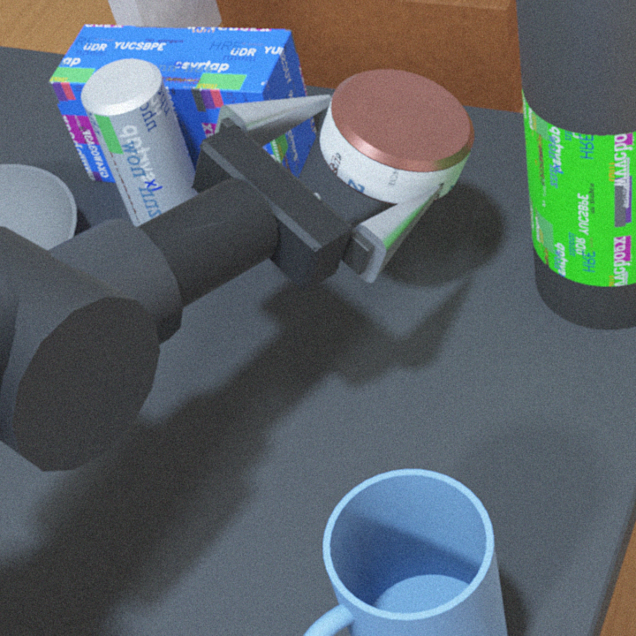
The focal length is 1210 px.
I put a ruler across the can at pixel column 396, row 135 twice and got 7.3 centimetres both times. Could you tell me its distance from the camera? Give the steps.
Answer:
True span = 7.3 cm (as stated)
Endpoints: (327, 114), (465, 160)
Span in the image = sqrt((465 - 327)^2 + (160 - 114)^2) = 145 px
Depth = focal length * true span / span in the image = 1210 * 7.3 / 145 = 60.9 cm
